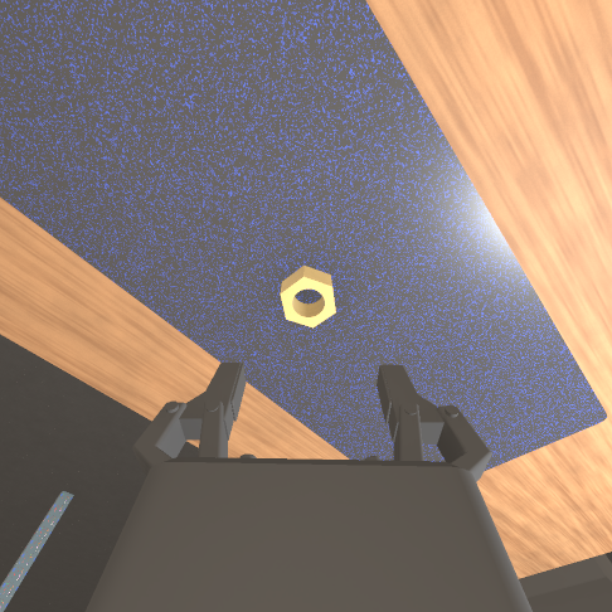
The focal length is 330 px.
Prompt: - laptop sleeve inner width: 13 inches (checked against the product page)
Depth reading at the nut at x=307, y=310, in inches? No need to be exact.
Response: 10 inches.

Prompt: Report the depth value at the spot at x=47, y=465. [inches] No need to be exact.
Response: 68 inches.

